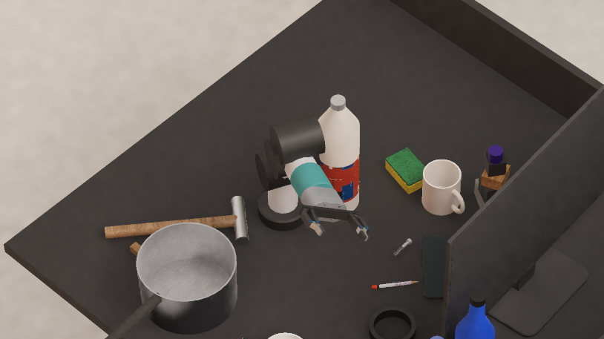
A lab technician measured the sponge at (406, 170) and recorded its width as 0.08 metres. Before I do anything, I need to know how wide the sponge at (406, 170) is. 0.08 metres wide.
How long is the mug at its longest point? It's 0.14 metres long.
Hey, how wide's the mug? 0.1 metres wide.
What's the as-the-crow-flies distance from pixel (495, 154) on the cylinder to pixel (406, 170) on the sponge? Straight line: 0.31 metres.
